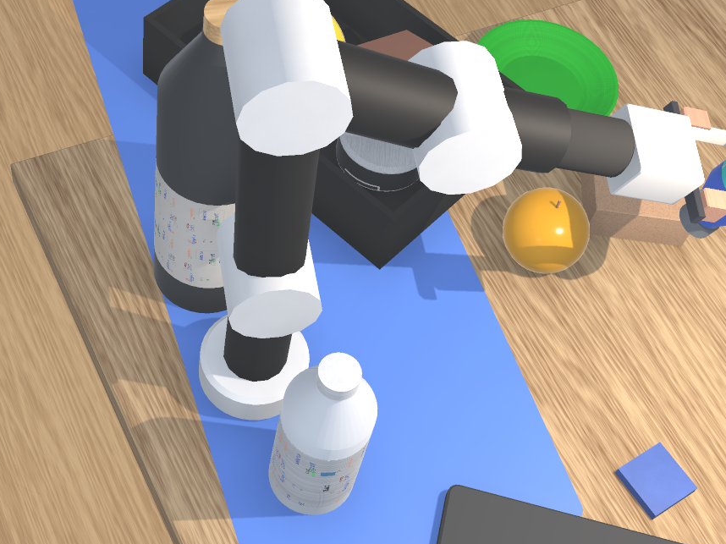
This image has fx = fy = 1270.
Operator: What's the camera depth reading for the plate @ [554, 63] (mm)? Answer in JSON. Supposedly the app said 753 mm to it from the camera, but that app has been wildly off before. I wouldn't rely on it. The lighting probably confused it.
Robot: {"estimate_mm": 1272}
